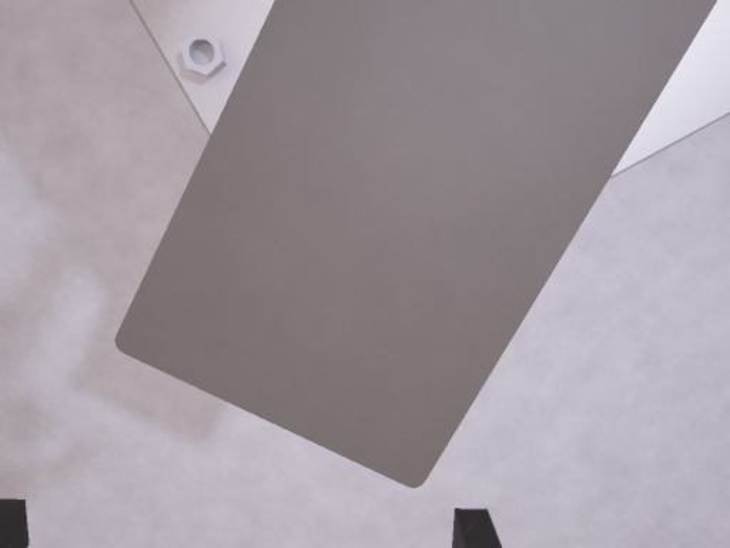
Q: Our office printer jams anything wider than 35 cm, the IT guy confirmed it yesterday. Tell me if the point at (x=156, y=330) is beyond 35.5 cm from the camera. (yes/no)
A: no
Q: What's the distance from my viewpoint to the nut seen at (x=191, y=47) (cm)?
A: 26.9
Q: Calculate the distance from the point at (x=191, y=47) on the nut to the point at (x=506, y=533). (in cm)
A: 123.3
